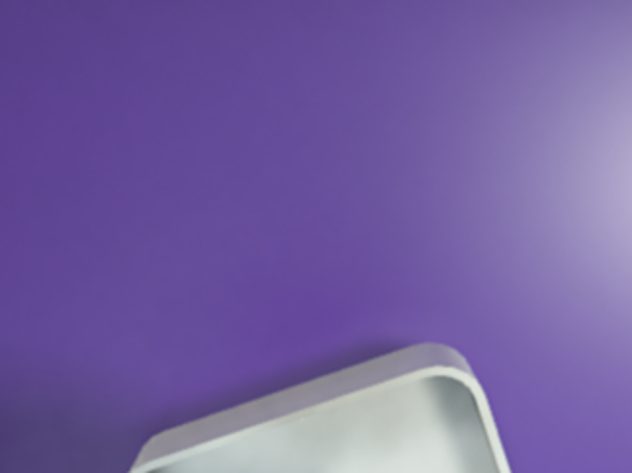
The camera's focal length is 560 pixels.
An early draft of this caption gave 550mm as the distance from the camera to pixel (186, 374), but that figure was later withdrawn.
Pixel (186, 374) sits 189mm from the camera.
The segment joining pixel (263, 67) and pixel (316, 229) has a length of 50mm.
